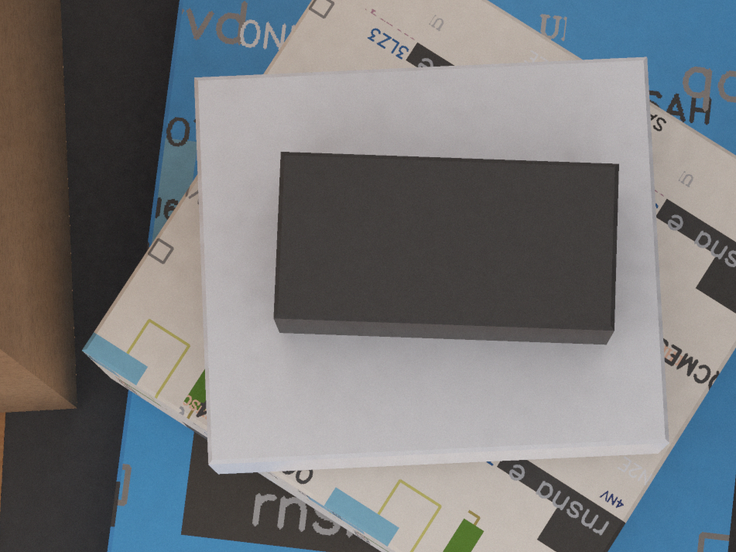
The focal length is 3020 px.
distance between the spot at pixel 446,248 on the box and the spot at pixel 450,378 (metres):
0.033
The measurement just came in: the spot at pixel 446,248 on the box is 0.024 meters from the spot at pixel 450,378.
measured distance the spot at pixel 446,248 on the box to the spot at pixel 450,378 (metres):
0.024
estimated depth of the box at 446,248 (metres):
0.399
